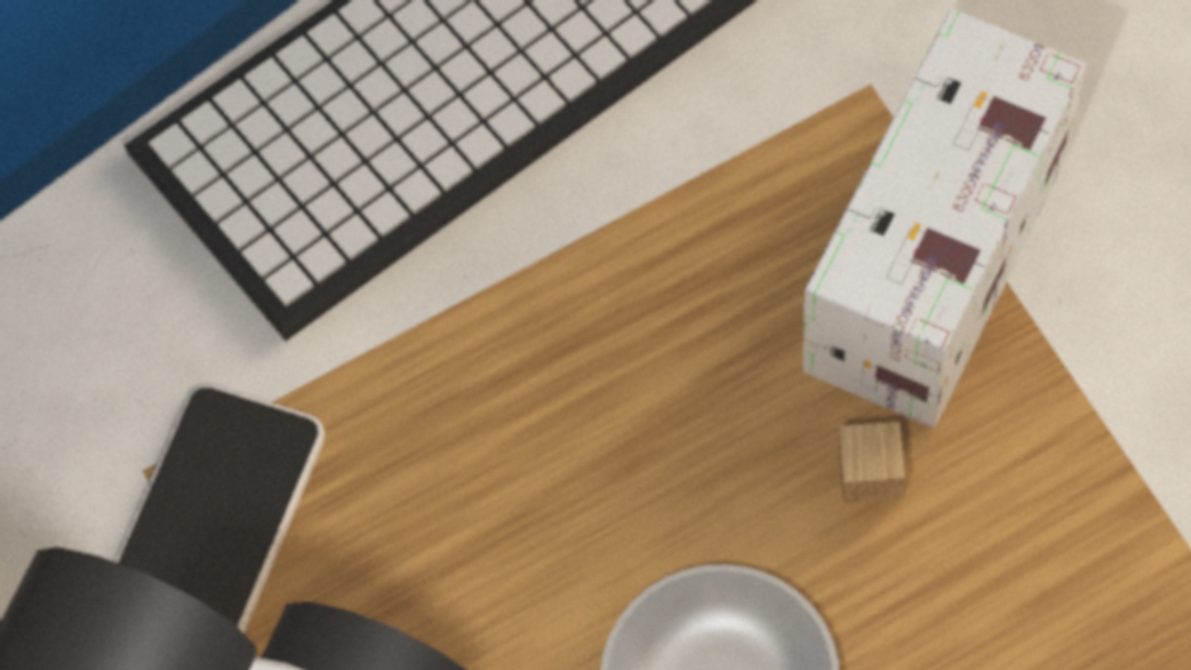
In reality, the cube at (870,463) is 0.03 metres wide.
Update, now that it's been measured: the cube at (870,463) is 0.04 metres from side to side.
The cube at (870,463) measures 0.04 metres across.
